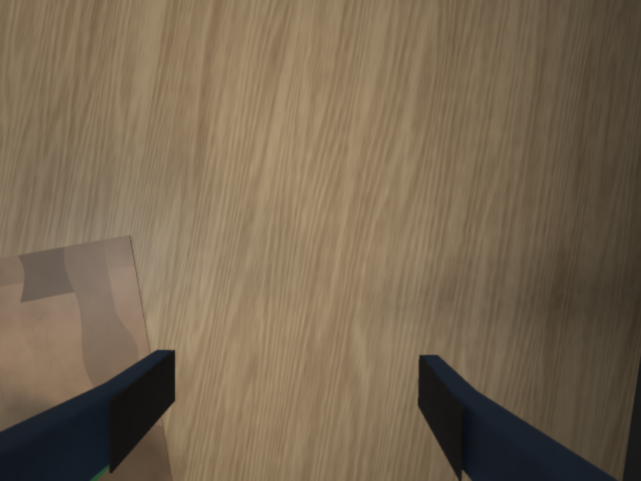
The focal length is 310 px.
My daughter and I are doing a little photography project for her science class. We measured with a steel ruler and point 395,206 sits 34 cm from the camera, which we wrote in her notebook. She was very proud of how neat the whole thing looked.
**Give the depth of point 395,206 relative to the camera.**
34 cm

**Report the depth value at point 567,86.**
~34.2 cm

